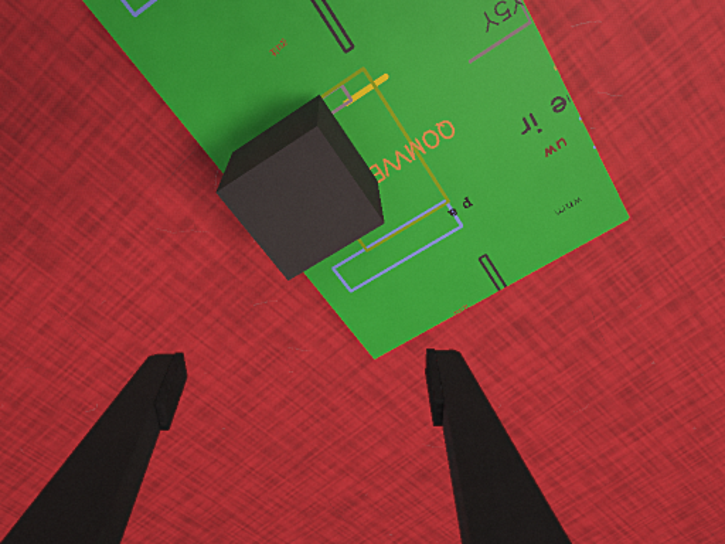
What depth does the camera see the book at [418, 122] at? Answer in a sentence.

The distance between the lens and the book at [418, 122] is 30.3 cm.

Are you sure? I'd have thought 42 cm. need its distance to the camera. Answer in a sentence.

In camera coordinates, the book at [418, 122] has a depth of 30.3 cm.

